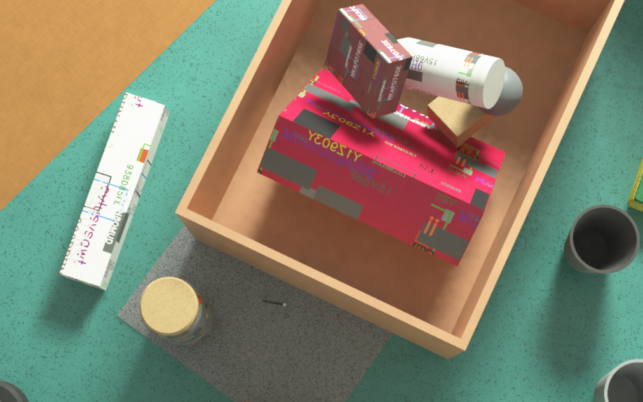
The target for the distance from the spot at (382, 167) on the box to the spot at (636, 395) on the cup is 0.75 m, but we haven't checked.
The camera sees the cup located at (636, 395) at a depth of 1.275 m.
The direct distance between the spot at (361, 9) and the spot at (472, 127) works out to 0.171 m.
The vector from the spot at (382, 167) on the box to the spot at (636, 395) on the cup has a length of 0.382 m.
